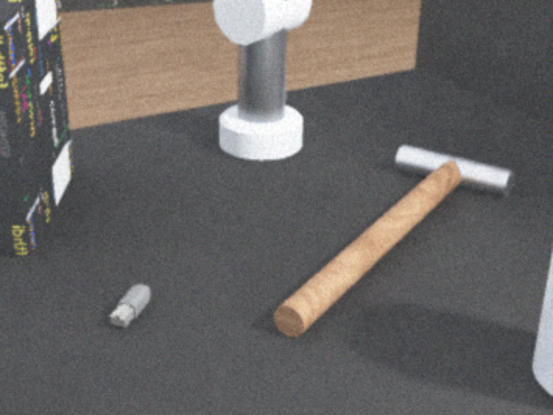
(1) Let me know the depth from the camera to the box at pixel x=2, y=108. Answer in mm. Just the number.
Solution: 697
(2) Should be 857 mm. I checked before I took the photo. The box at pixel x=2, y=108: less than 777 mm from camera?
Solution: No
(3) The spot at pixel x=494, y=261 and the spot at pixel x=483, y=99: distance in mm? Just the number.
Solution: 490
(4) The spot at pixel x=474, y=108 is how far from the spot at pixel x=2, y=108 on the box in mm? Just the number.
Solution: 722
